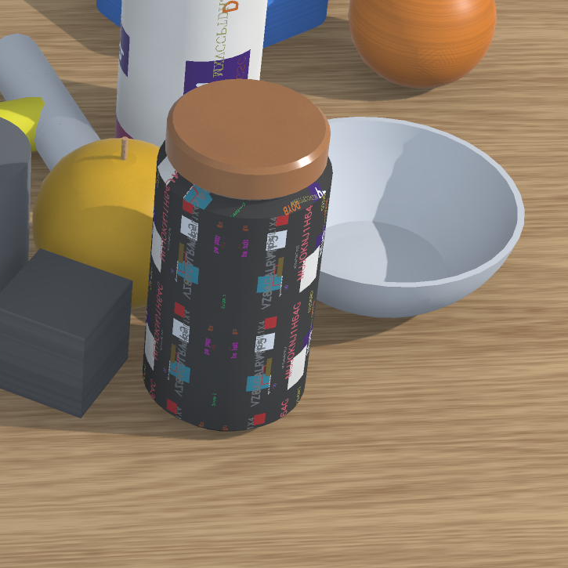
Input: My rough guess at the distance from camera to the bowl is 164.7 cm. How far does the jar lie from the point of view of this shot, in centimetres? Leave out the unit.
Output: 83.8
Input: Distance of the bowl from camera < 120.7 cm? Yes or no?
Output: yes
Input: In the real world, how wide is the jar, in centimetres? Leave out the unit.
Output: 6.5
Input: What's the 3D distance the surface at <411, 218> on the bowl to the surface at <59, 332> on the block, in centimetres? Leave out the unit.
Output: 20.4
